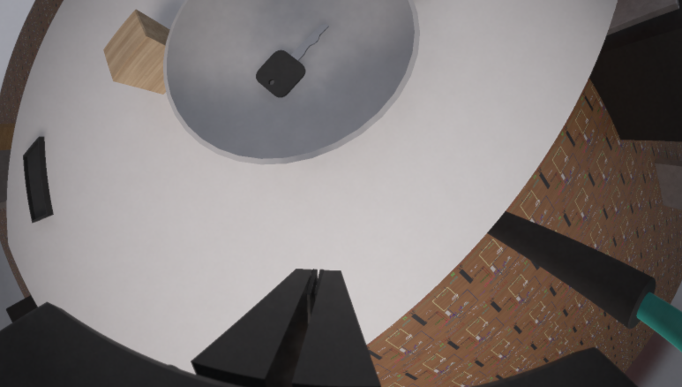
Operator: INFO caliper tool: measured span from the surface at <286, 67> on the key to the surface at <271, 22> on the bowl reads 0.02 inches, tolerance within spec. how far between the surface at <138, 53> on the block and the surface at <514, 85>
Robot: 10.4 inches
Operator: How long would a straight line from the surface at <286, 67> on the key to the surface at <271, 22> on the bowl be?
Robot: That 0.02 inches doesn't fit this picture. I'd estimate 1.7 inches.
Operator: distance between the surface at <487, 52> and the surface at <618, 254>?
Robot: 75.5 inches
